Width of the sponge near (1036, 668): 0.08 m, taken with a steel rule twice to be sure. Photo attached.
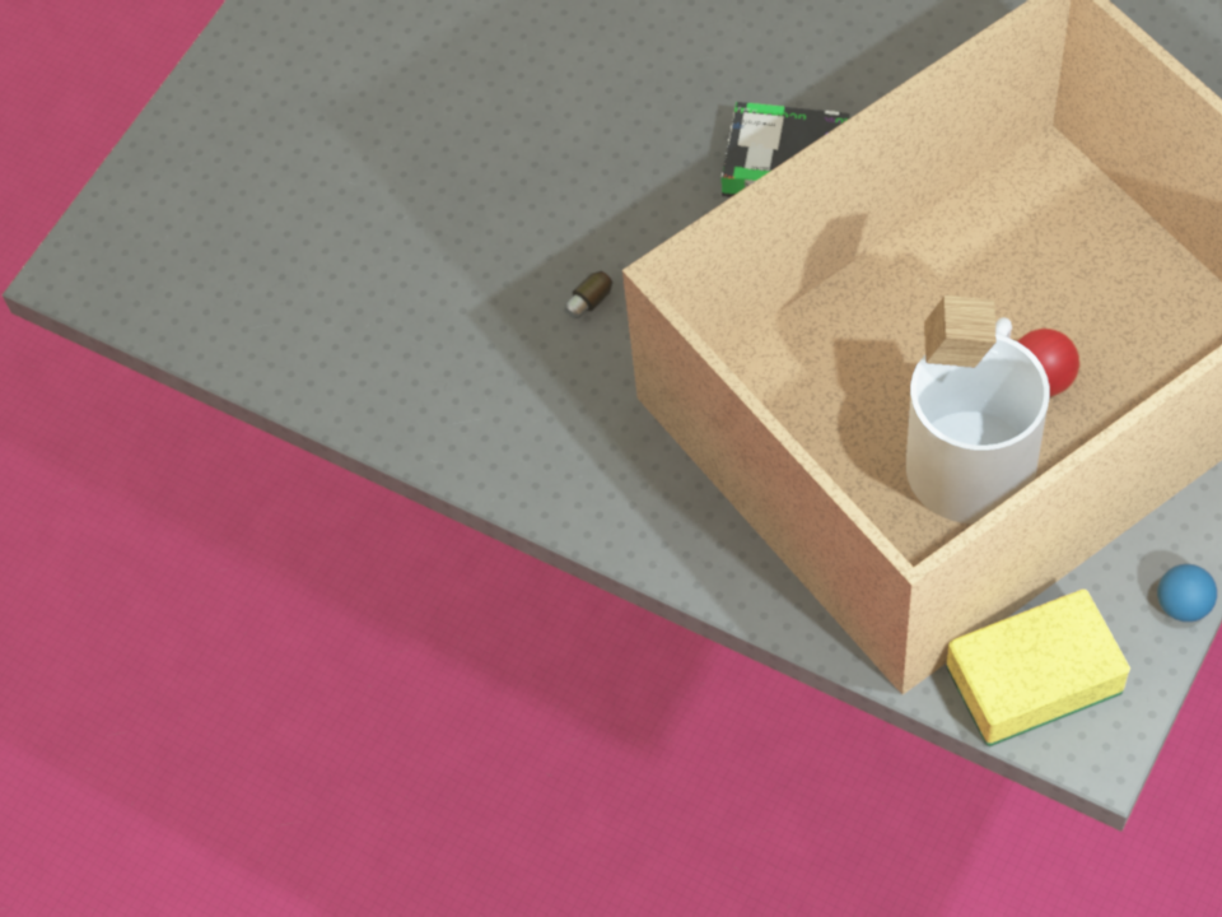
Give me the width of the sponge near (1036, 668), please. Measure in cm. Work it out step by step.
Physical size ≈ 8.0 cm (your figure)
Answer: 8.0 cm
